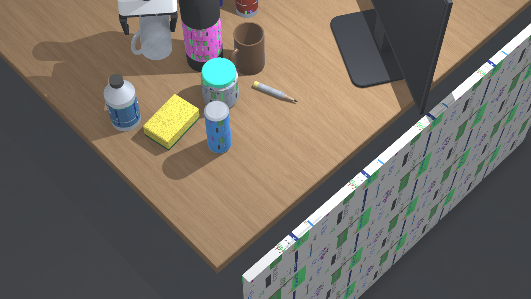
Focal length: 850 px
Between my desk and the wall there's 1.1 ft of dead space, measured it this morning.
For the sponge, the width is 0.3 ft.
